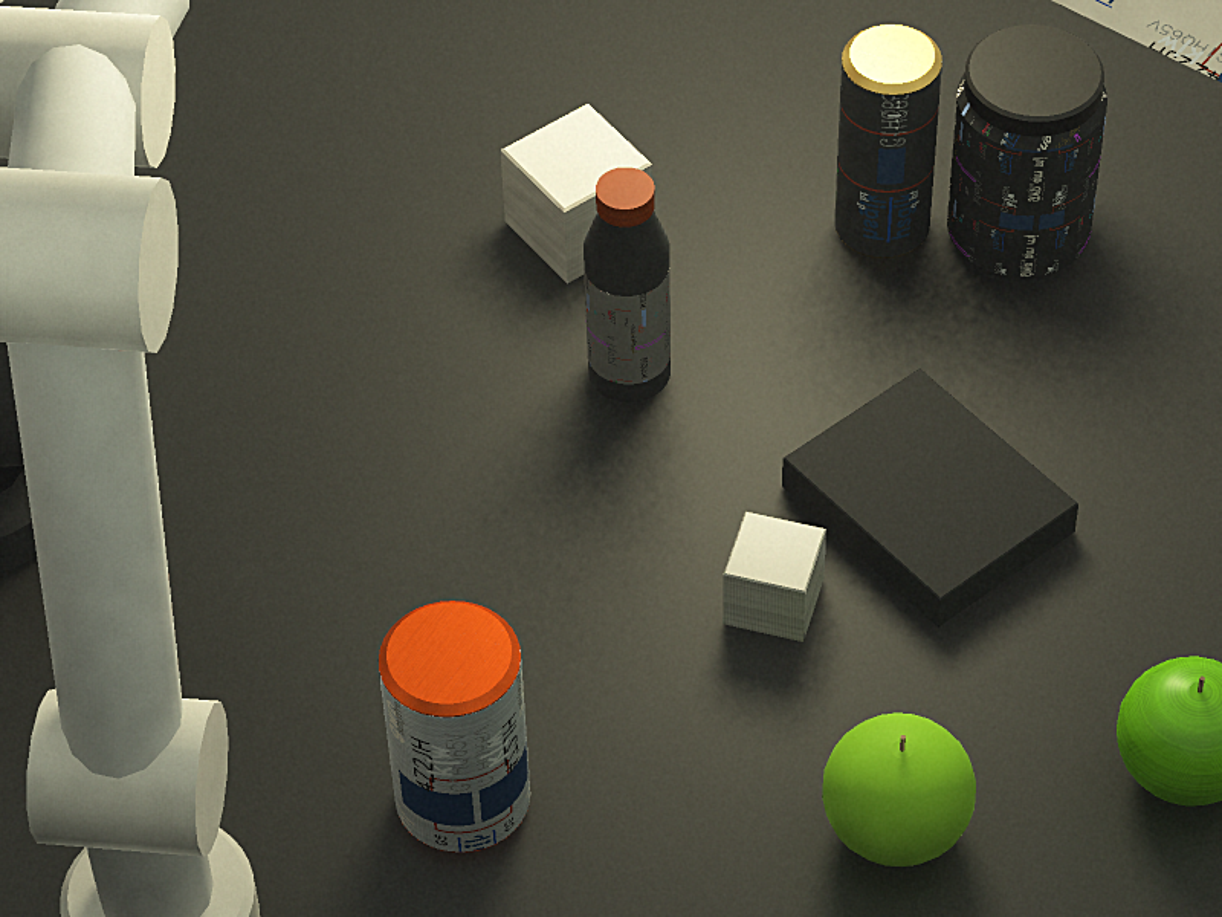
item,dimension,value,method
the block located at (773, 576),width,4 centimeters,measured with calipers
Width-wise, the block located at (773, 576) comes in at 4 centimeters.
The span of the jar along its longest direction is 11 centimeters.
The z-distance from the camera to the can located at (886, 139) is 146 centimeters.
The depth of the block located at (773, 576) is 137 centimeters.
